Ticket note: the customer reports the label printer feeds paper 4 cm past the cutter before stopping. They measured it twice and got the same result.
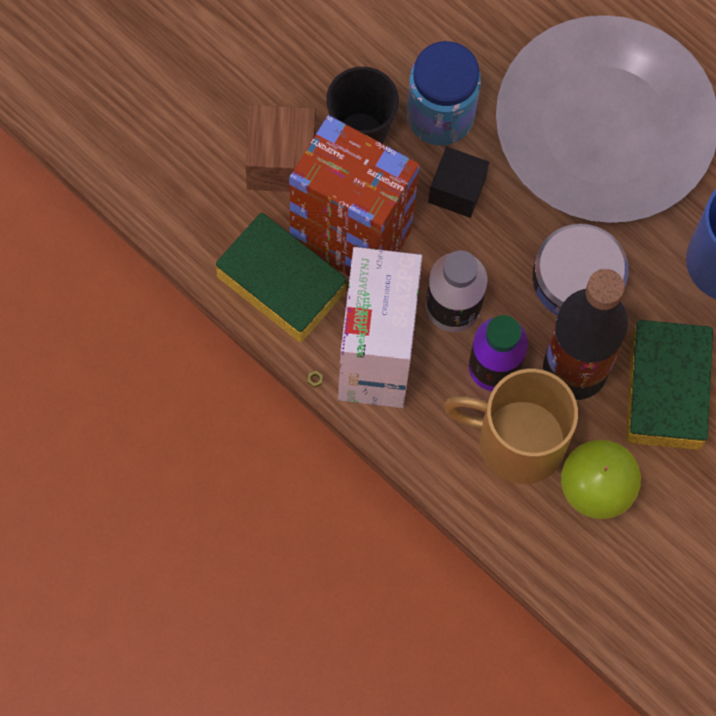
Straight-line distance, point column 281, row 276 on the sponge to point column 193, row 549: 92 cm.
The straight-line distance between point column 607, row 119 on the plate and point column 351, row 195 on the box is 33 cm.
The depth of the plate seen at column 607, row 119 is 230 cm.
